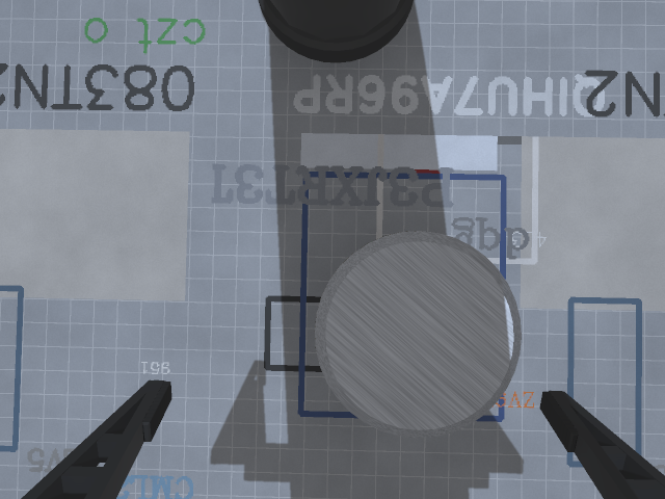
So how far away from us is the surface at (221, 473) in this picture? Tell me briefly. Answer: Estimated at 29.6 centimetres.
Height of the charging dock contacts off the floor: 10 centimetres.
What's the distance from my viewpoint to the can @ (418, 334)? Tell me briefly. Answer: Approximately 18.7 centimetres.
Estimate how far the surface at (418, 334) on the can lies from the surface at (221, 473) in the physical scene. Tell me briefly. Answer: About 17.1 centimetres apart.
